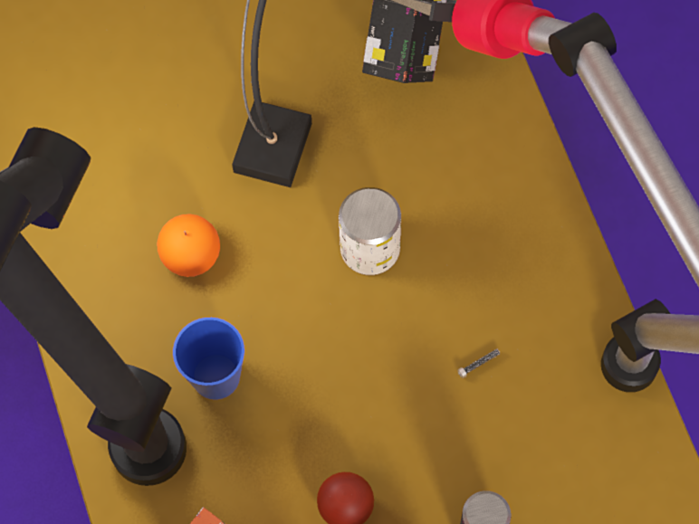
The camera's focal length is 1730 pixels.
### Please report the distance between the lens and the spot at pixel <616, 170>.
The depth is 2.84 m.

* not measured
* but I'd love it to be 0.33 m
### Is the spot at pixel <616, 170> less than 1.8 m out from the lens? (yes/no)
No.

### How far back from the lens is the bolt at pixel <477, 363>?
Estimated at 2.08 m.

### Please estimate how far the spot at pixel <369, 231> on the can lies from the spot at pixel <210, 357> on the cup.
Approximately 0.25 m.

